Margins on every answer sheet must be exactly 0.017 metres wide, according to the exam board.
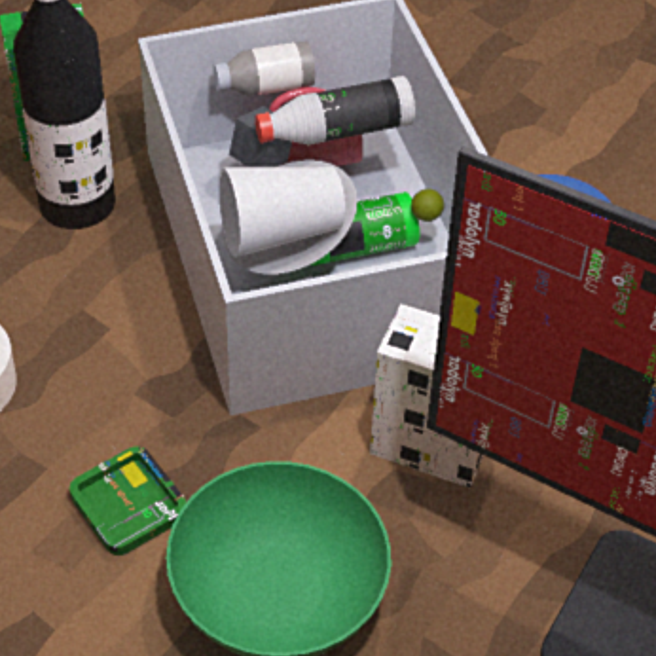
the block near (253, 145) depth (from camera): 1.62 metres
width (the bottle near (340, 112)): 0.05 metres
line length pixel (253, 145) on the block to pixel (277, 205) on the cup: 0.15 metres
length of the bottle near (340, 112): 0.17 metres
